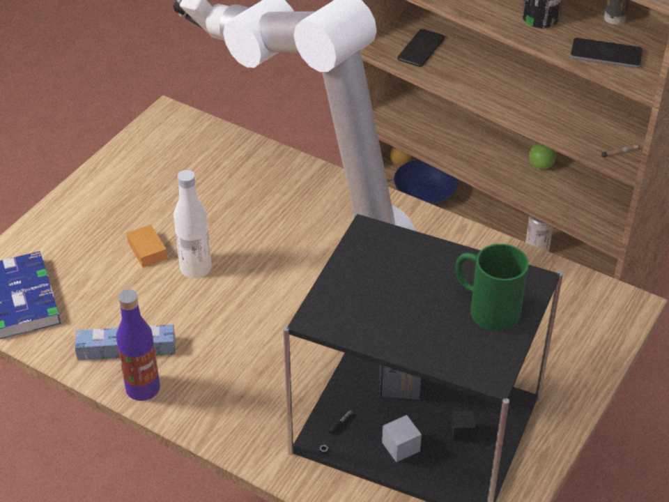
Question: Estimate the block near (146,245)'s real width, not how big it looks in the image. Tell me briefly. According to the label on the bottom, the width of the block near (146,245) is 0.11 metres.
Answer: The stated value is 0.11 metres.

